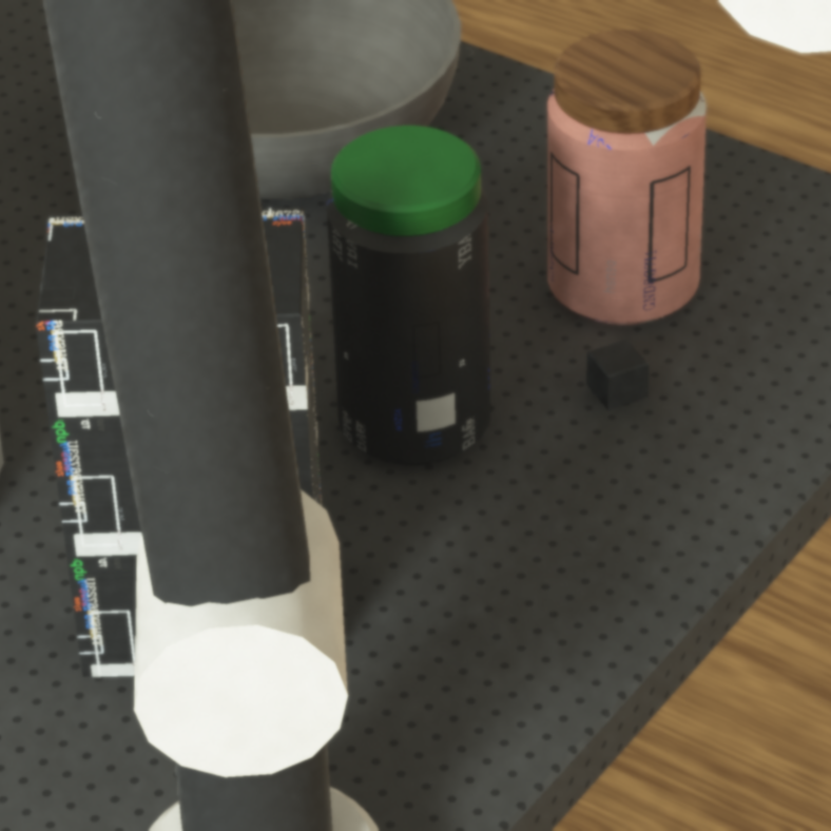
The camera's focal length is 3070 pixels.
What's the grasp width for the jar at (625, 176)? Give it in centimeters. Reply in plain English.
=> Around 7 cm, I'd say.
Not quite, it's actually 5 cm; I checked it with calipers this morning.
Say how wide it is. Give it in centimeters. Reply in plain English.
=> It's 5 cm.
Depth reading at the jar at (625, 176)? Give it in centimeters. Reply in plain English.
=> 98 cm.
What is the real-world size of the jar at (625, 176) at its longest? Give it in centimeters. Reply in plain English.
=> It's 10 cm long.
